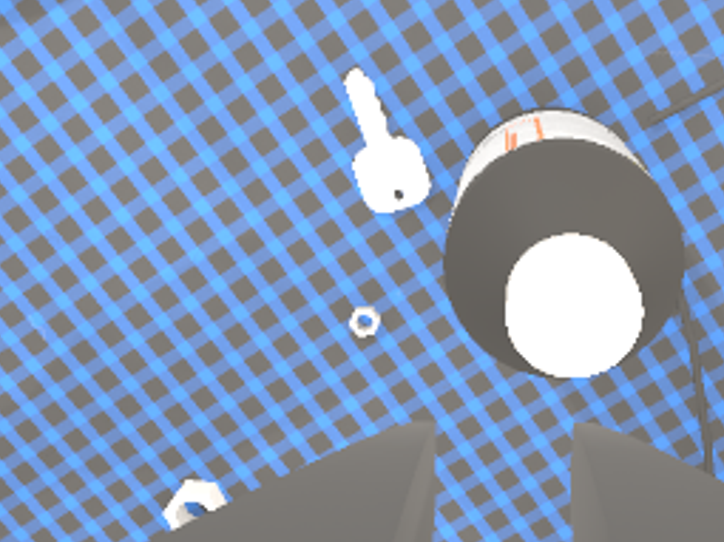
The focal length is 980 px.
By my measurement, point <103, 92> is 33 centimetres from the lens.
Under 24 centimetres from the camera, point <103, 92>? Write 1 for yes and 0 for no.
0
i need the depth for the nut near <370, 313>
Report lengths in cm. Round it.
33 centimetres
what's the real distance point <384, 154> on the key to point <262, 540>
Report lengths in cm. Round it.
24 centimetres
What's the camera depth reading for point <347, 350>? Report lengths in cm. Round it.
34 centimetres
